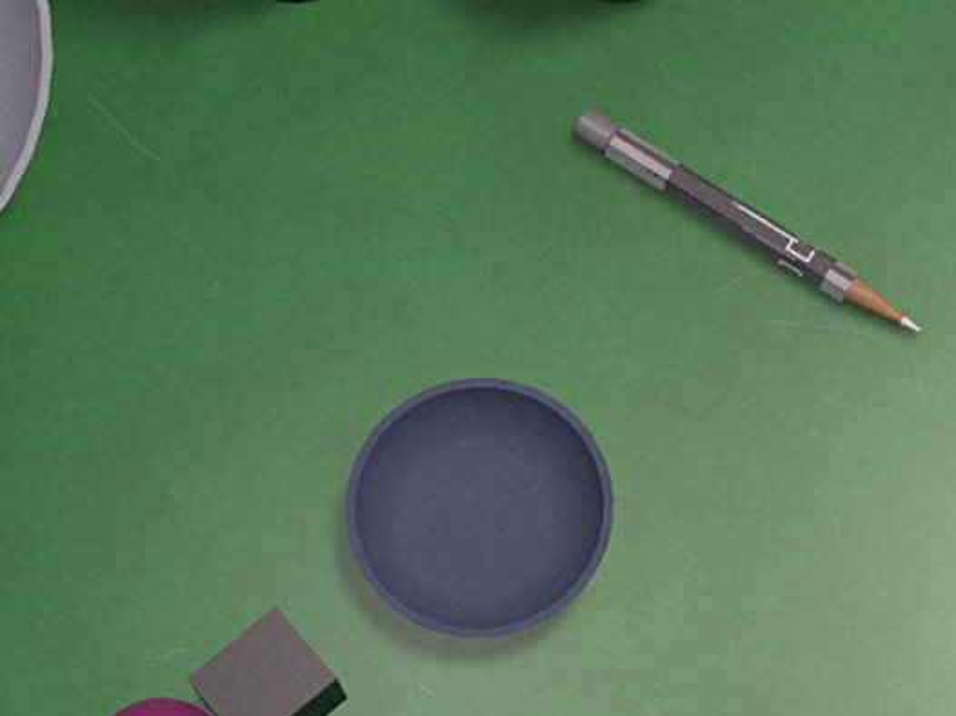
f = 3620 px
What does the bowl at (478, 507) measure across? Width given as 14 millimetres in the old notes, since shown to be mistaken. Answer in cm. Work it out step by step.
Depth ≈ 110.7 cm
Edge pixels: (346, 507), (613, 507)
Span in the image = 613 - 346 = 267 px
Real span = depth * span in the image / focal length = 110.7 * 267 / 3620 = 8.2 cm
